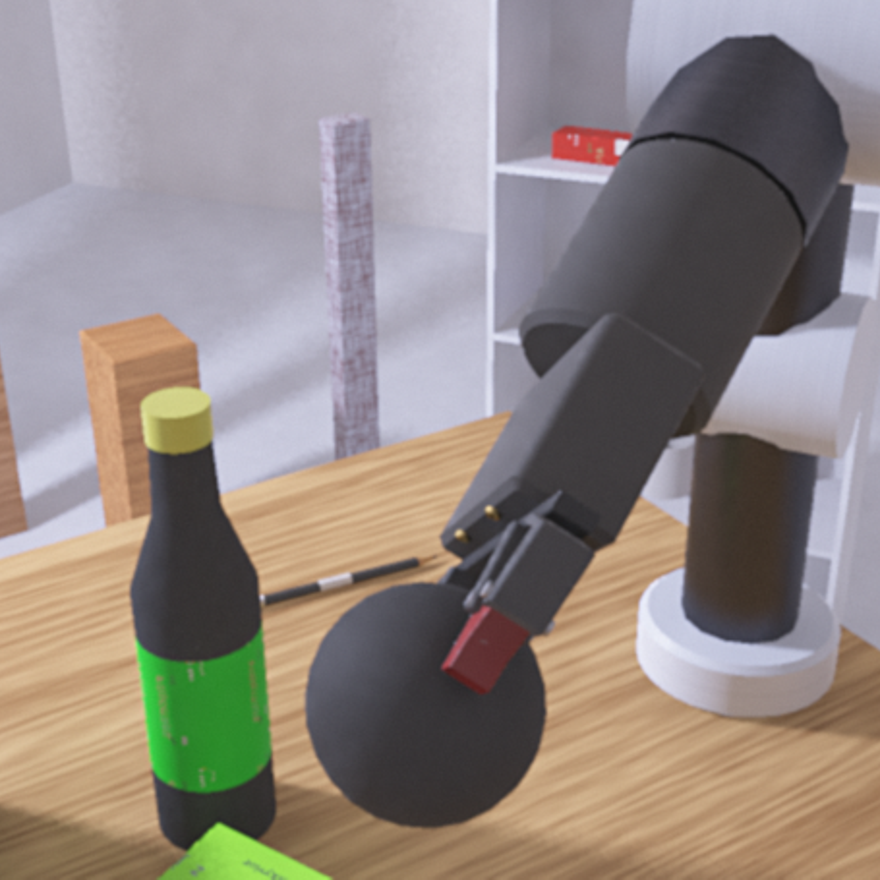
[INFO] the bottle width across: 6 cm
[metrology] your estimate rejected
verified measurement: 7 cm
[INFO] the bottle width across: 7 cm
